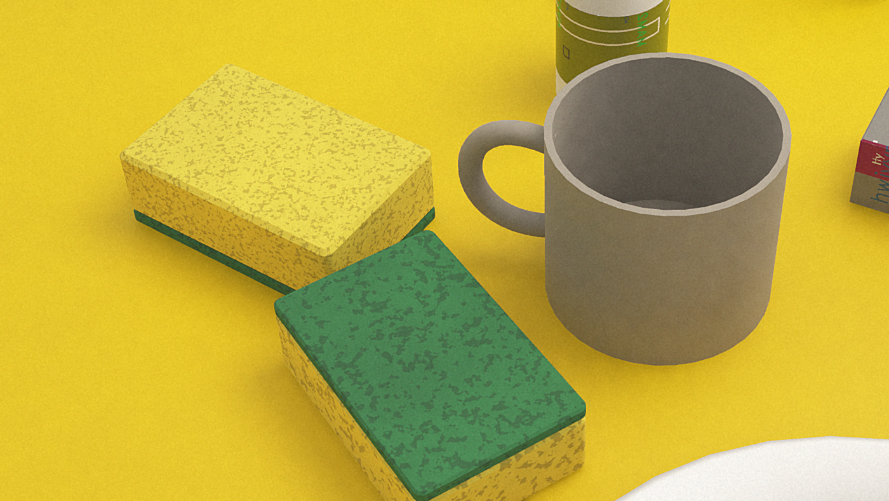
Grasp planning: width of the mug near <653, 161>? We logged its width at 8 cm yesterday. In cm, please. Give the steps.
Real span = 8.0 cm (your figure)
There's nothing to calculate: the width is 8.0 cm.
